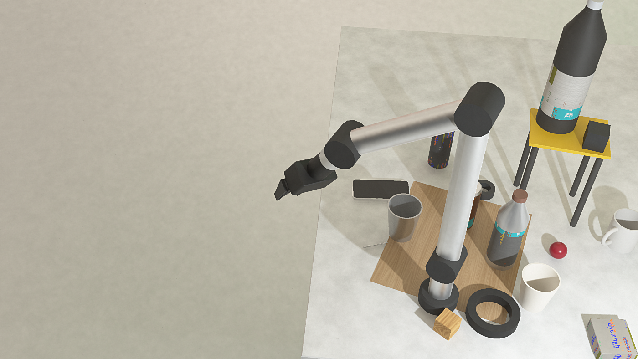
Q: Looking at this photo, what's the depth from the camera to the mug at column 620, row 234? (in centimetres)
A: 157.3 cm
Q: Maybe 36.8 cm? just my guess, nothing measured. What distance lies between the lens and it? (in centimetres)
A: 157.3 cm
